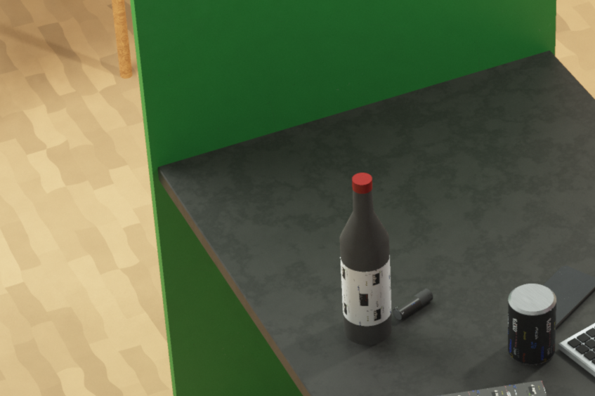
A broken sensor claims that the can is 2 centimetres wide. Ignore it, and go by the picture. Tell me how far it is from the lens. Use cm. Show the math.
True span ≈ 7.2 cm
Endpoints: (508, 324), (555, 324)
Span in the image = 555 − 508 = 47 px
Focal length ≈ 2530 px
Depth = focal length × true span / span in the image = 2530 × 7.2 / 47 = 387.6 cm
